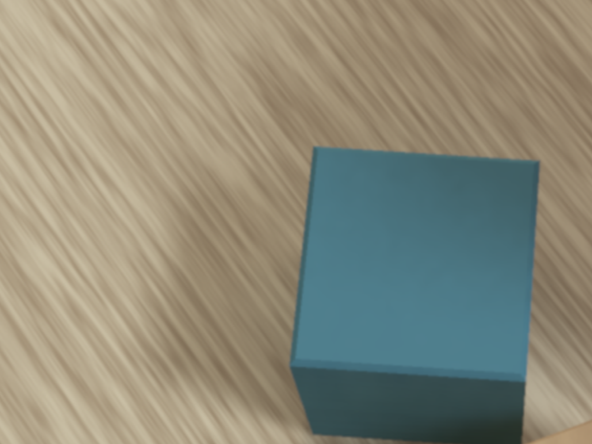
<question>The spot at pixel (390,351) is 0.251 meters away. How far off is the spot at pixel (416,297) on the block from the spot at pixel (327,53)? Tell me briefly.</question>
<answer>0.065 meters</answer>
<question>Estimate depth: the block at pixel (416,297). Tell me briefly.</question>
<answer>Depth: 0.253 meters.</answer>
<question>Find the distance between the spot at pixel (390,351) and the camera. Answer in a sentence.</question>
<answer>The camera is 0.251 meters from the spot at pixel (390,351).</answer>
